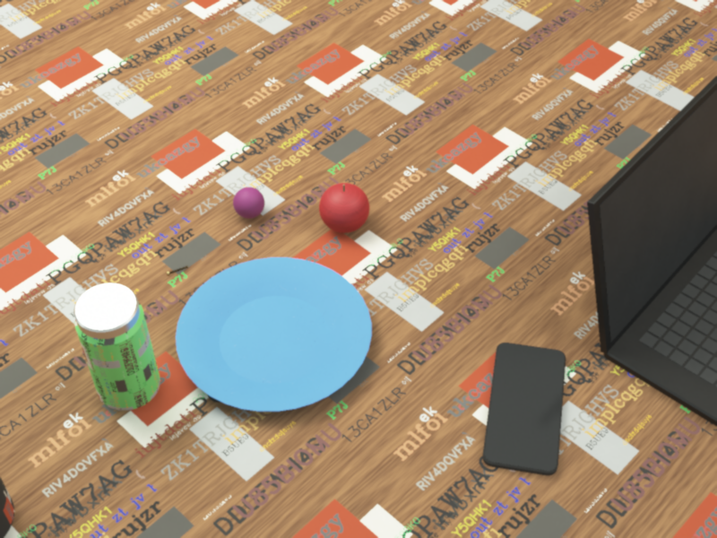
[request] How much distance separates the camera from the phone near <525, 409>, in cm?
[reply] around 112.5 centimetres
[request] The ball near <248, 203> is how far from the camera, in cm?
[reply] around 129.9 centimetres
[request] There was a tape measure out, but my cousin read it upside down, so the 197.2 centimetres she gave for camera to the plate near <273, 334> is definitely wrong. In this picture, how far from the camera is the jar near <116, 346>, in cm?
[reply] around 104.9 centimetres
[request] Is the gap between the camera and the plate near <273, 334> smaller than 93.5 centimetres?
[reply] nope
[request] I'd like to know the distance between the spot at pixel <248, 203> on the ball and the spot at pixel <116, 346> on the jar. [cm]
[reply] around 31.5 centimetres
